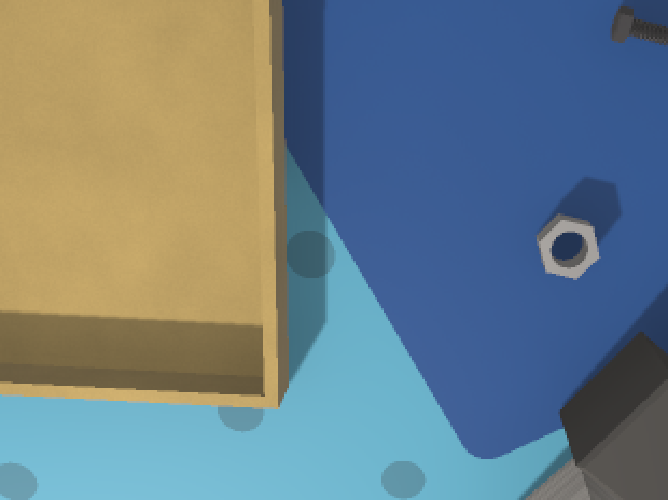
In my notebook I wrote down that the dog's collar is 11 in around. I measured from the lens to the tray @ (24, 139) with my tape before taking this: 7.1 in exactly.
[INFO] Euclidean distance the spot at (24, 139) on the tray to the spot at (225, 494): 3.8 in
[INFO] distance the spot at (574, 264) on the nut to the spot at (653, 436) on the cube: 1.7 in
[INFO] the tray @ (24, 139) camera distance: 7.1 in
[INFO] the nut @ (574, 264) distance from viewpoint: 6.6 in
